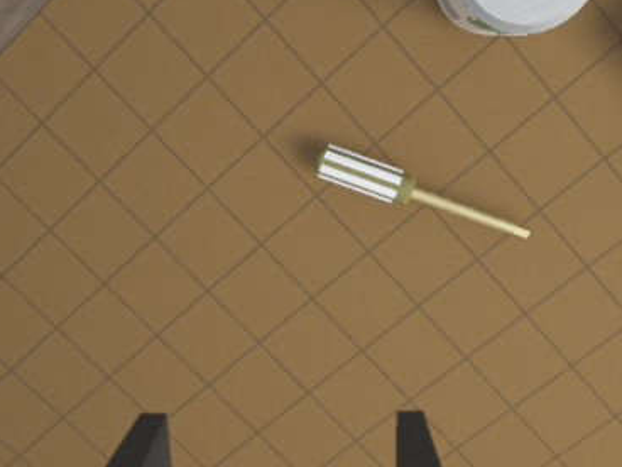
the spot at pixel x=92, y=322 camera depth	493 mm
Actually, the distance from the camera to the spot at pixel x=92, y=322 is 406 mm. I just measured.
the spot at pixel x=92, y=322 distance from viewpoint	406 mm
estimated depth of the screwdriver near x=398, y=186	345 mm
